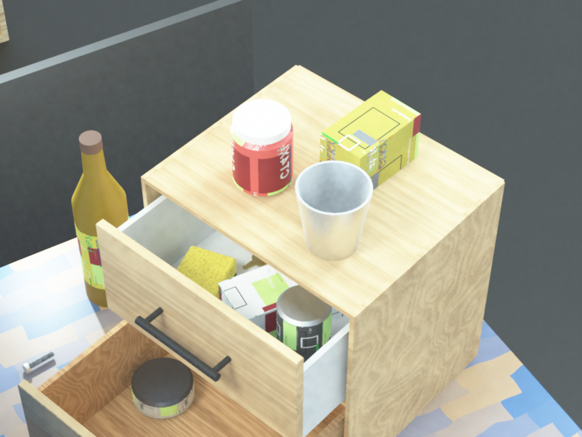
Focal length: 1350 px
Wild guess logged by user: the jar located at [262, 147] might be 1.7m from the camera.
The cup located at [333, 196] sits 1.6m from the camera.
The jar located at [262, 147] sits 1.6m from the camera.
